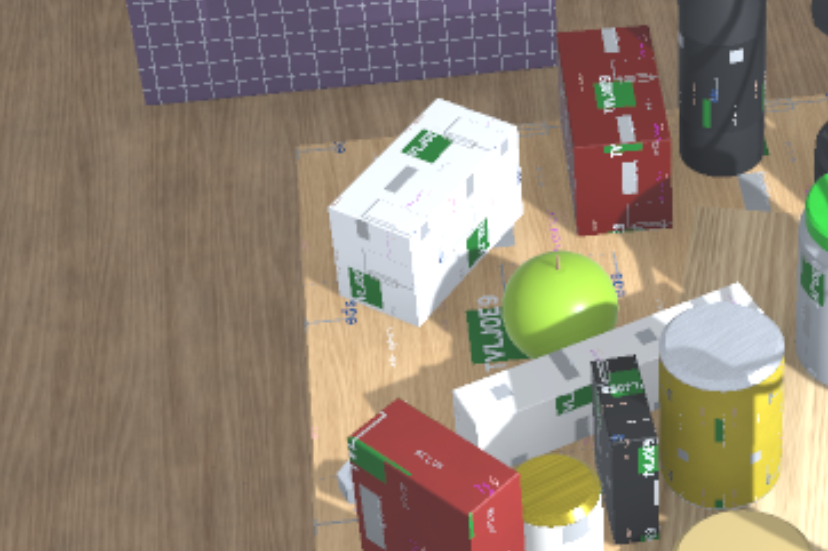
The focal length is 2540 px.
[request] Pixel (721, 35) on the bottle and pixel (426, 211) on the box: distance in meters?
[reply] Going straight from pixel (721, 35) on the bottle to pixel (426, 211) on the box covers 0.23 meters.
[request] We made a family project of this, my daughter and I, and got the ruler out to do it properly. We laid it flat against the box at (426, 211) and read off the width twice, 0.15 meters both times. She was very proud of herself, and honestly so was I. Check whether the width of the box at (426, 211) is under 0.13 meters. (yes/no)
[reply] no
